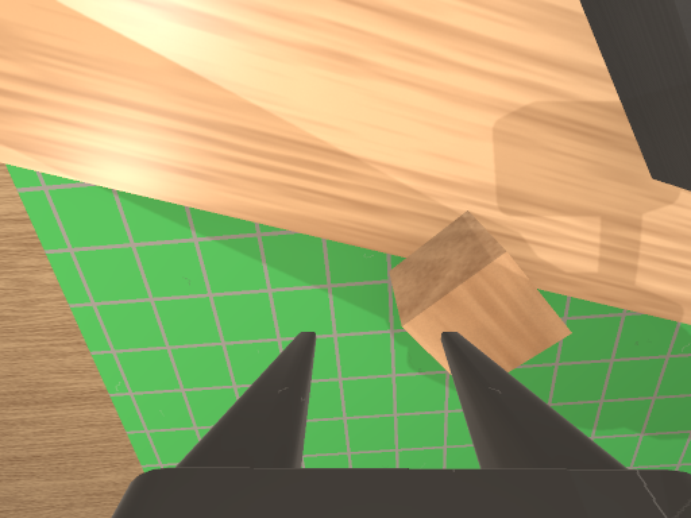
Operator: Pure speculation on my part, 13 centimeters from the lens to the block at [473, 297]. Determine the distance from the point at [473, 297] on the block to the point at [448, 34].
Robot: 10.2 centimeters
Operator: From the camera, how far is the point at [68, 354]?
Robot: 119.2 centimeters
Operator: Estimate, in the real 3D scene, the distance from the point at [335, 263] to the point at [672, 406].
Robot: 22.6 centimeters
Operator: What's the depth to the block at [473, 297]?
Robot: 14.6 centimeters
